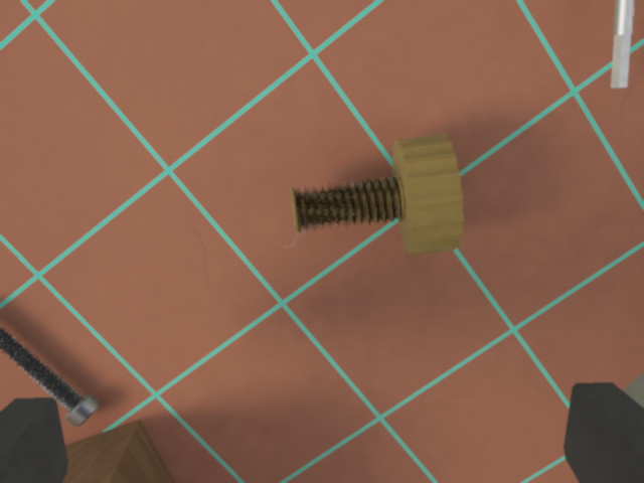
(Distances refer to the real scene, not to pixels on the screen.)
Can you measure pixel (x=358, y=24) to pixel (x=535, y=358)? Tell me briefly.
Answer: They're about 91 mm apart.
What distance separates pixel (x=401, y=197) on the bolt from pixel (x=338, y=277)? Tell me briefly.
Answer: I get 30 mm.
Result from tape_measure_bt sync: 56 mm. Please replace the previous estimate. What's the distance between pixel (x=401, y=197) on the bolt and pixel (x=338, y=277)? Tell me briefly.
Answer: It comes to 56 mm.
